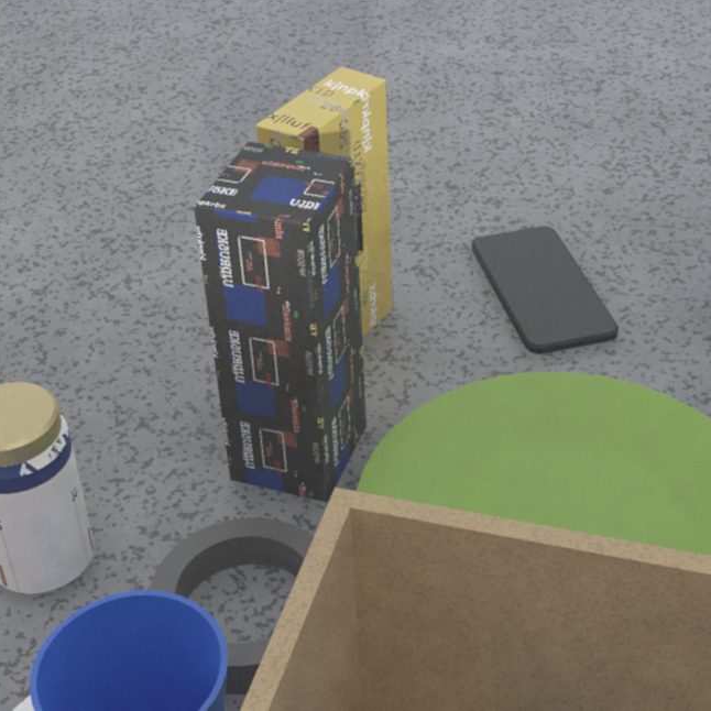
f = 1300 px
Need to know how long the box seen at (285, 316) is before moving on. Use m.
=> 0.218
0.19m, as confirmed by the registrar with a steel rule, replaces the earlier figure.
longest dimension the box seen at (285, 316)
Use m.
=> 0.19
